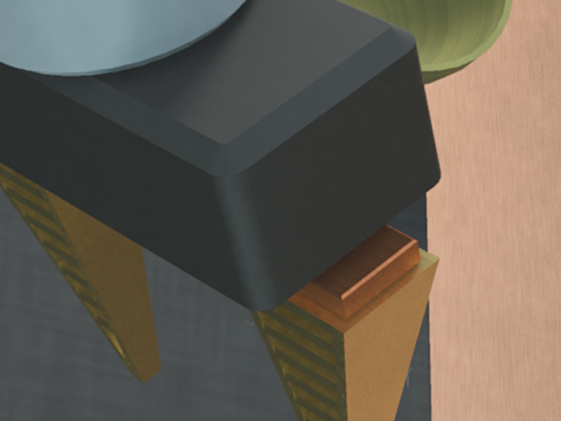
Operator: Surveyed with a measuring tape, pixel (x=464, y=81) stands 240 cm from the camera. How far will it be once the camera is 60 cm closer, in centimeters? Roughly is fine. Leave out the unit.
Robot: 180
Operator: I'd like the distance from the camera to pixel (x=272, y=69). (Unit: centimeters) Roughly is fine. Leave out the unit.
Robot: 55
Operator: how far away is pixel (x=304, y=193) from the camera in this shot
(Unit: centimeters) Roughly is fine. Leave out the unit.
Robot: 55
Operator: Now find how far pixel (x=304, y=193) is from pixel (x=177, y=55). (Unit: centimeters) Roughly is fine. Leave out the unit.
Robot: 5
